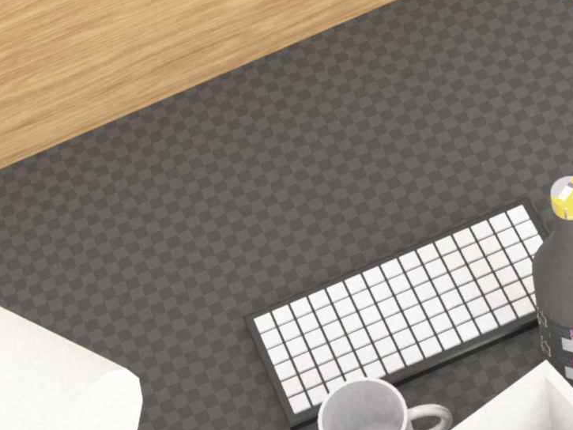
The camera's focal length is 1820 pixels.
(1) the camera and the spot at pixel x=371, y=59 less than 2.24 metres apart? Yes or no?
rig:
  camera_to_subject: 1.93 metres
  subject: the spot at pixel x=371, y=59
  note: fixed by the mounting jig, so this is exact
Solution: yes
